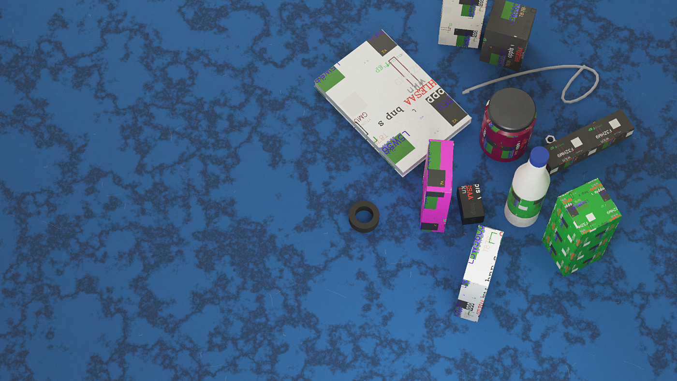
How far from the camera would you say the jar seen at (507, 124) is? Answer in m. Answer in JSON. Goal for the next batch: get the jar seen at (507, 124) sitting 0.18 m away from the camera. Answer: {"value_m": 2.39}
